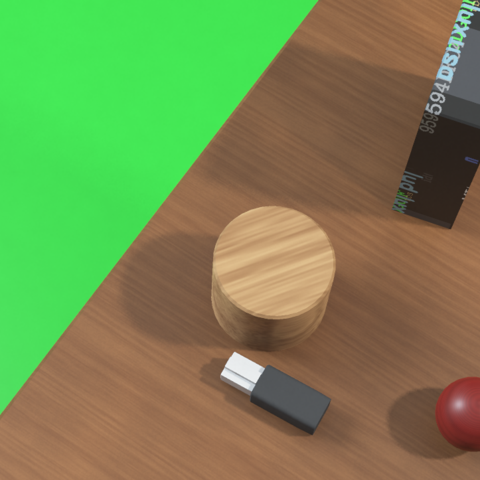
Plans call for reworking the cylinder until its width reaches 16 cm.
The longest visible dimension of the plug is 4.5 cm.
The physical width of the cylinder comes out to 4.8 cm.
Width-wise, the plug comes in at 1.7 cm.
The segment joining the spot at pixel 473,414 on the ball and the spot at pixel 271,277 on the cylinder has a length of 9.7 cm.
